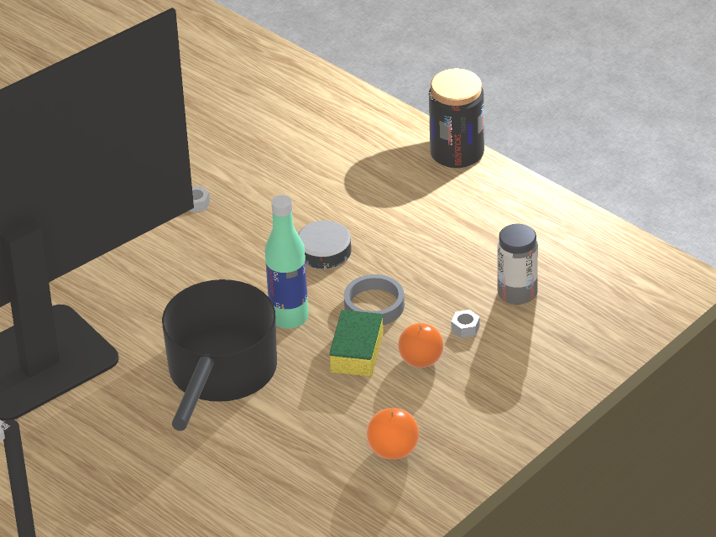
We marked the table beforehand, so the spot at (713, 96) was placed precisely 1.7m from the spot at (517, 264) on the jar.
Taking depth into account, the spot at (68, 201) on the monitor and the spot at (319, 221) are 0.6m apart.
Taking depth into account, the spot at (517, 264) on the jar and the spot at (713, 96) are 1.7m apart.
